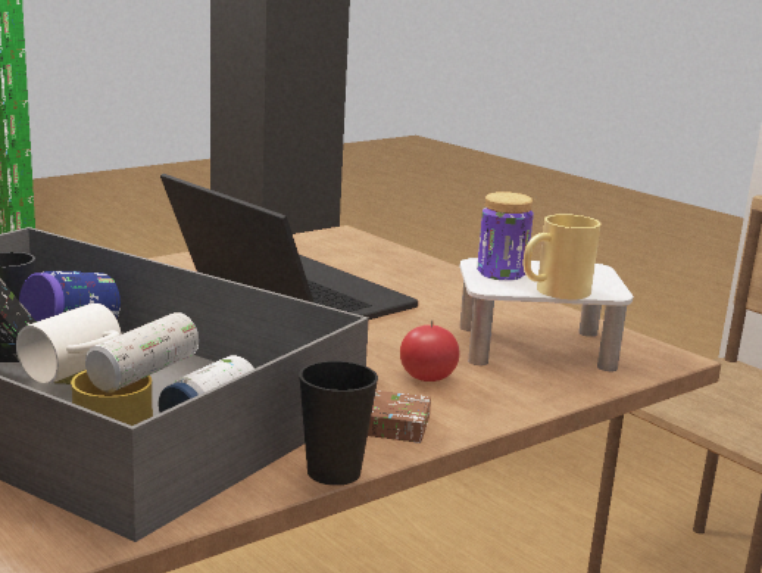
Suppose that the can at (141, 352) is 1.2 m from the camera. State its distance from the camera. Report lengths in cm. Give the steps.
Distance from the camera ≈ 120.0 cm (given)
Answer: 120.0 cm
